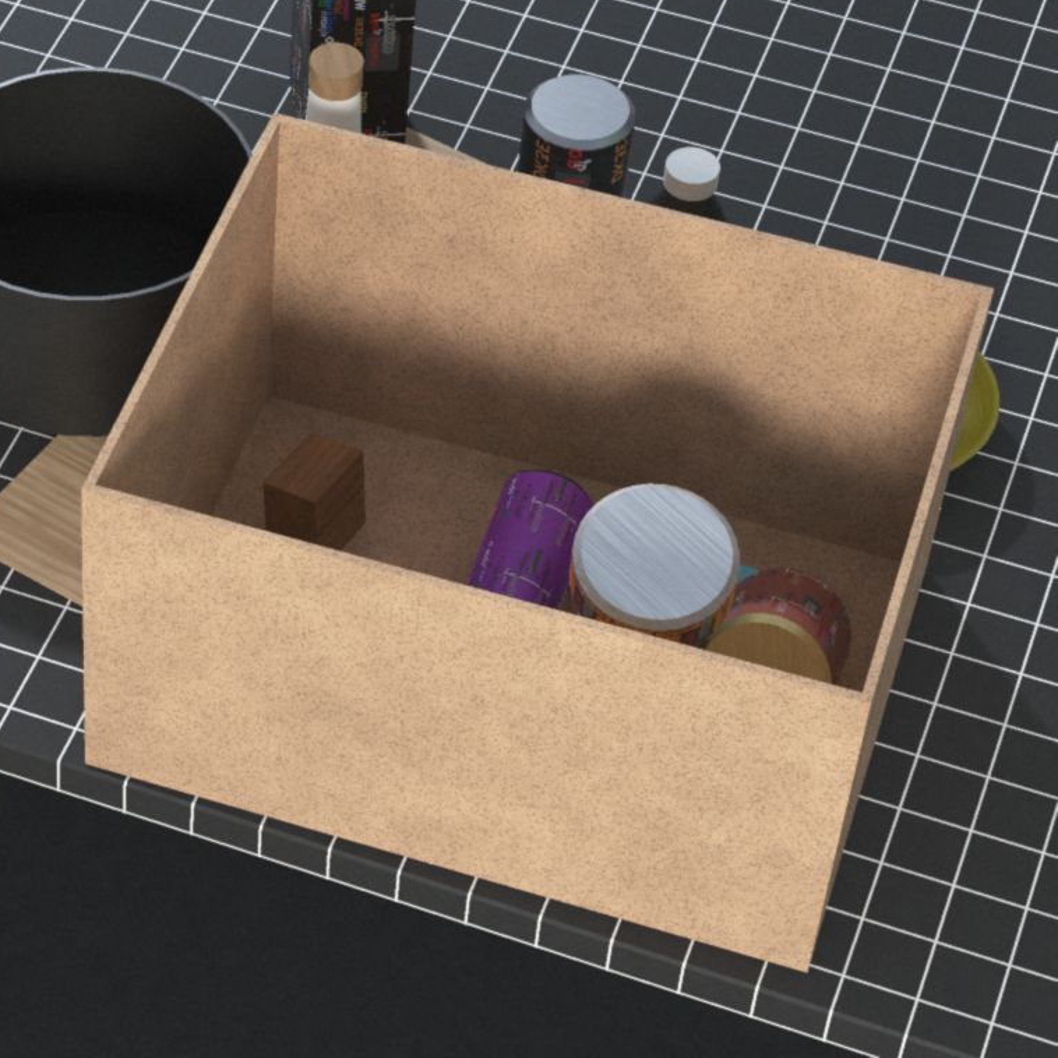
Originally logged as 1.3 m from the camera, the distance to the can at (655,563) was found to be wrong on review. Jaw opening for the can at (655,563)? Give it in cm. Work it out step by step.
Distance from the camera ≈ 186.5 cm
Edges: (575, 537), (736, 581)
Span in the image = √((736 − 575)² + (581 − 537)²) = 167 px
Focal length ≈ 3660 px
Physical span = distance from the camera × span in the image / focal length = 186.5 × 167 / 3660 = 8.5 cm
